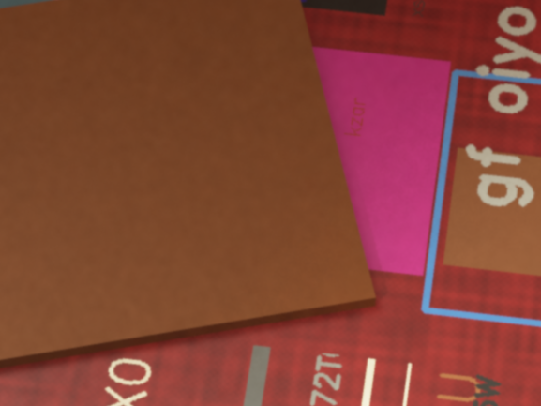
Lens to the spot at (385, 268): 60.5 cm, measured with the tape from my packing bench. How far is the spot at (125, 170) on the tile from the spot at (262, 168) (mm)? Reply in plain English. It comes to 29 millimeters.
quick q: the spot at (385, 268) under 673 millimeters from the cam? yes
